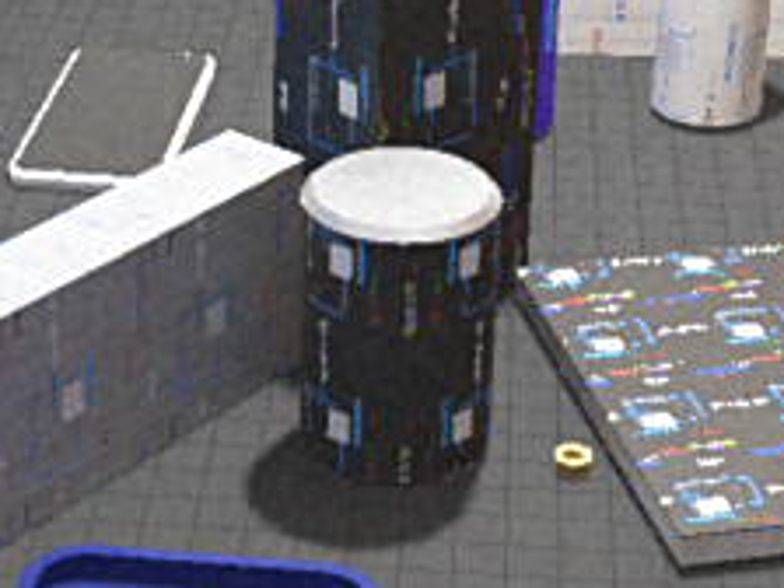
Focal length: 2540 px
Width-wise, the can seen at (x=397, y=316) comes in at 7 cm.
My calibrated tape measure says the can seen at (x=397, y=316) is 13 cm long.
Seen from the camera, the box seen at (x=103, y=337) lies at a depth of 96 cm.
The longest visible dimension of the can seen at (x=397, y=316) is 13 cm.
